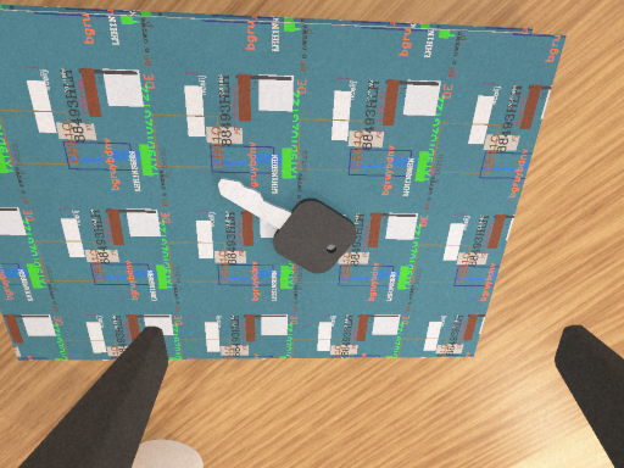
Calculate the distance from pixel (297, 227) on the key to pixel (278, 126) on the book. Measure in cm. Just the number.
3.9
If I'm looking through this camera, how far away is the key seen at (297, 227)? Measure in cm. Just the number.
17.8
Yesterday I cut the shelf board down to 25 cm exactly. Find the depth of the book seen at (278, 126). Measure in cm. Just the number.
16.1
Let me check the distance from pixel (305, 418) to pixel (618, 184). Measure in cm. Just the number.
20.3
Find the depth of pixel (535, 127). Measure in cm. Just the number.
16.7
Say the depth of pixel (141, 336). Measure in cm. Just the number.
9.6
